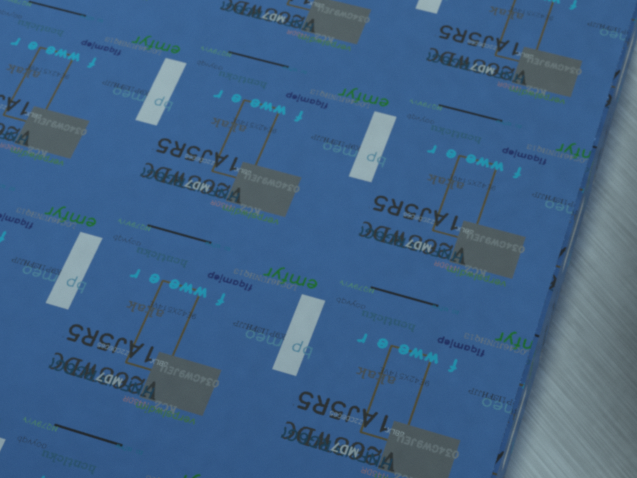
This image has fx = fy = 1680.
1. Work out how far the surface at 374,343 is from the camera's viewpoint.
Approximately 368 millimetres.
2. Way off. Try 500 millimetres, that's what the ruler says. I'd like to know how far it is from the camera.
500 millimetres.
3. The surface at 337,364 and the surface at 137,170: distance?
Approximately 95 millimetres.
